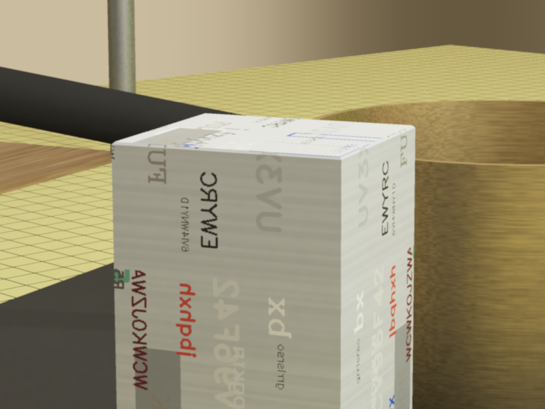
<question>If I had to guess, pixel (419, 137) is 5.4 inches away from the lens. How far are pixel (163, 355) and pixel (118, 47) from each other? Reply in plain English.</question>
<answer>Estimated: 26.4 inches.</answer>
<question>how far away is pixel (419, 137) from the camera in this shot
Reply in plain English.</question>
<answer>Approximately 31.4 inches.</answer>
